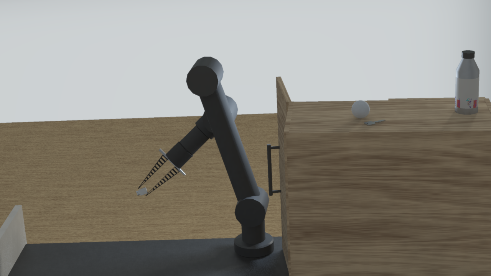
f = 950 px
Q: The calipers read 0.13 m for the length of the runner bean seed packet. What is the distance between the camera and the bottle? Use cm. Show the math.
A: Real size ≈ 5.3 cm
Opposite edges: (455, 82), (478, 82)
Size in the image = 478 - 455 = 23 px
Depth = focal length * real size / size in the image = 950 * 5.3 / 23 = 218.9 cm
